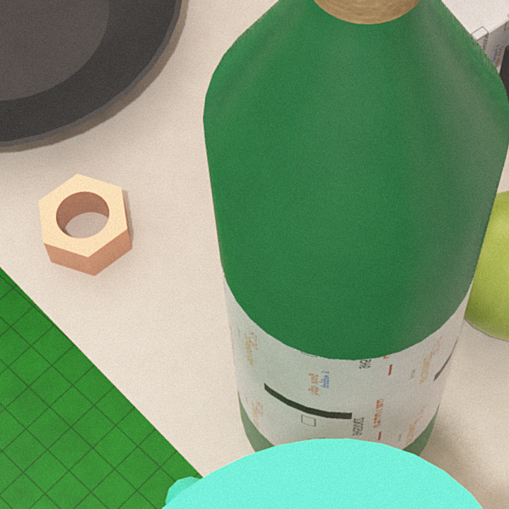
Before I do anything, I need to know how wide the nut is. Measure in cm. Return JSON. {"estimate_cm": 3.9}
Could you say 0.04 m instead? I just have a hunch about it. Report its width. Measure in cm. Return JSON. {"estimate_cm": 3.9}
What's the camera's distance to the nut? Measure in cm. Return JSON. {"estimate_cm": 60.9}
